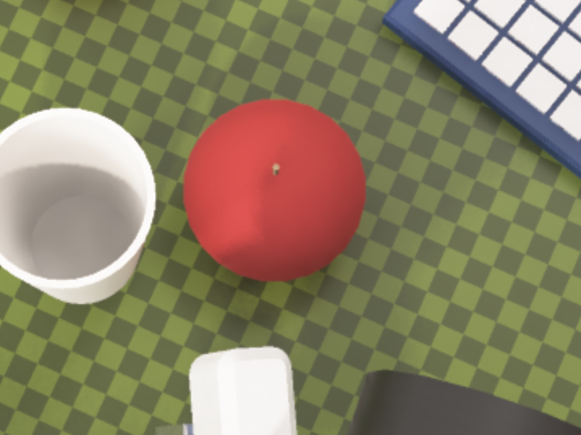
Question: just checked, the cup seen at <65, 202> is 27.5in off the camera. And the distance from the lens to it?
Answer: That's 27.5in.

